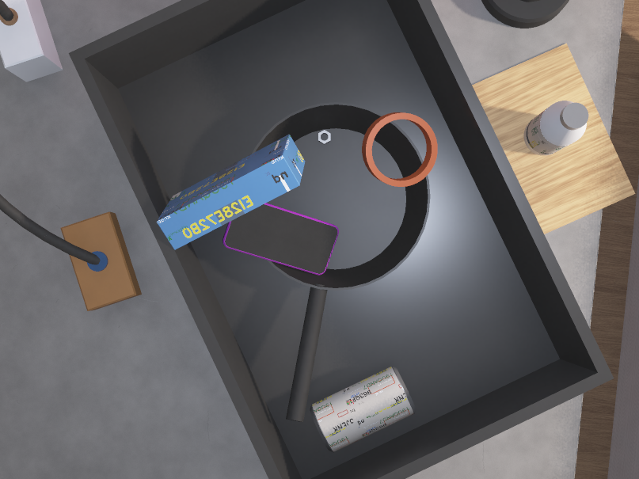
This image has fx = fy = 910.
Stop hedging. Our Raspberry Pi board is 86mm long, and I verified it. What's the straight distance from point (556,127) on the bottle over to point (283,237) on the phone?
359mm
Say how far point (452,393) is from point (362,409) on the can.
138mm
